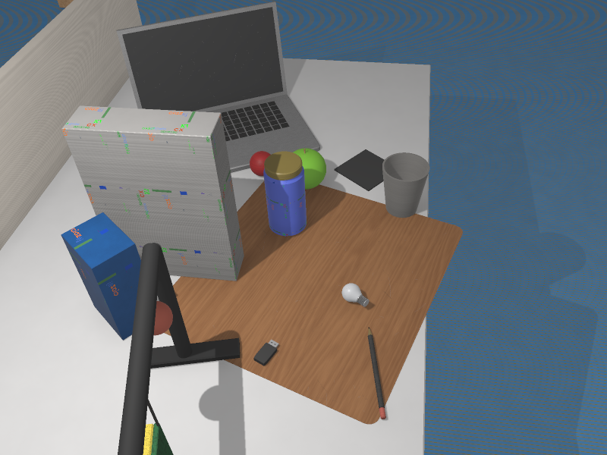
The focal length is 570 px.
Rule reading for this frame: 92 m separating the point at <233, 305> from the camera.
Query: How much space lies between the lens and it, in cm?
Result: About 91.8 cm, going by the photo. Is 92 m a typo?
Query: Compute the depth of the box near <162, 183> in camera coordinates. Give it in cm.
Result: Roughly 82.4 cm from the viewpoint.
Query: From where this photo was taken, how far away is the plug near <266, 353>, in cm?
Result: Somewhere near 84.3 cm.
